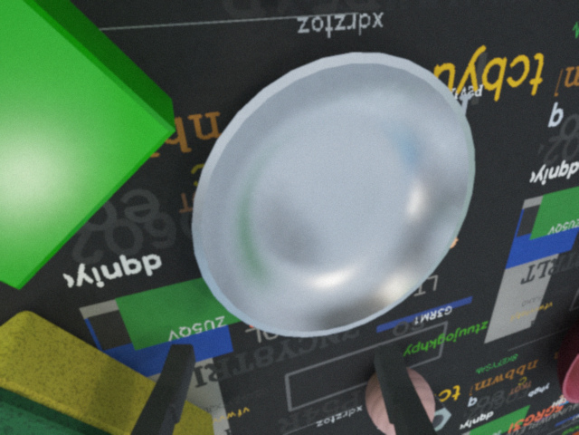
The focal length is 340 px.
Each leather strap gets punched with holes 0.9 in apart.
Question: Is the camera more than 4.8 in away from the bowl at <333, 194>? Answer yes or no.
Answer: yes

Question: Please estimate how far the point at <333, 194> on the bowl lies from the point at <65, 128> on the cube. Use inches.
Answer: about 4 in

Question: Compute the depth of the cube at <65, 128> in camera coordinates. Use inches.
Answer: about 2.6 in

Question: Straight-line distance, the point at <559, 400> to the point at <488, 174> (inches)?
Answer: about 12.1 in

